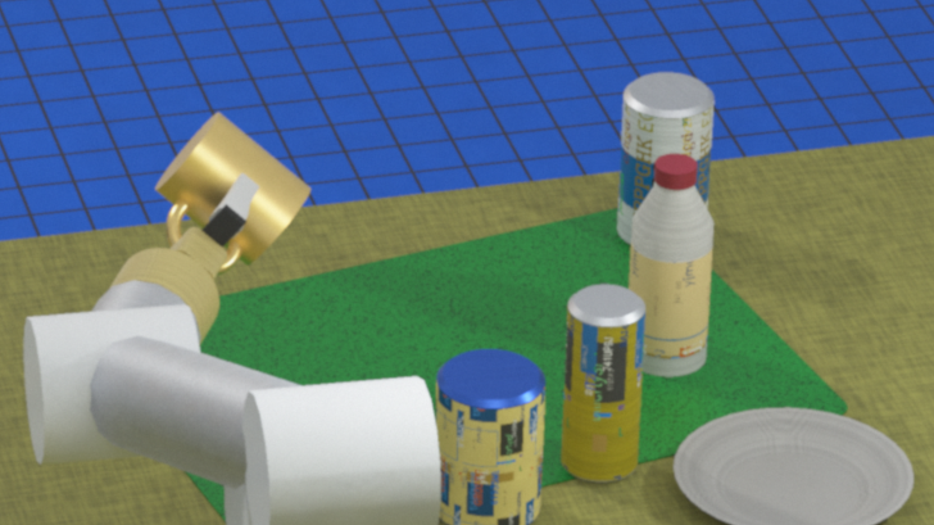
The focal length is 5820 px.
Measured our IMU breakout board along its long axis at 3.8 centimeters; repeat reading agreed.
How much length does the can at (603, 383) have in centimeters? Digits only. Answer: 14
